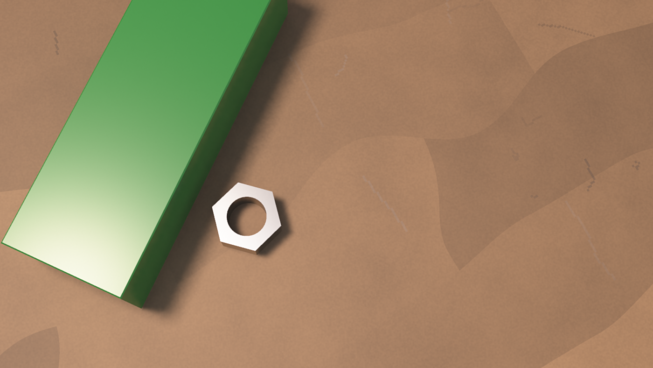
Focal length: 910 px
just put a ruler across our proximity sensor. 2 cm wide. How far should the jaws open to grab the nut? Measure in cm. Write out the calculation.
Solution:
Distance: about 28.4 cm
Edges: (216, 226), (277, 211)
Apparent span = sqrt((277 - 216)^2 + (226 - 211)^2) = 63 px
Real span = distance * apparent span / focal length = 28.4 * 63 / 910 = 2.0 cm
